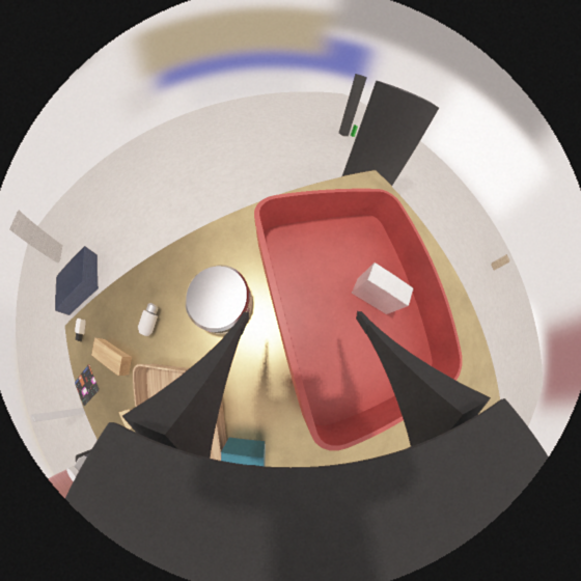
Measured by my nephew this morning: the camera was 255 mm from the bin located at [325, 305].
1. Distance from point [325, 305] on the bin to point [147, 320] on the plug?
249 mm
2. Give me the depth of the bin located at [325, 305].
255 mm
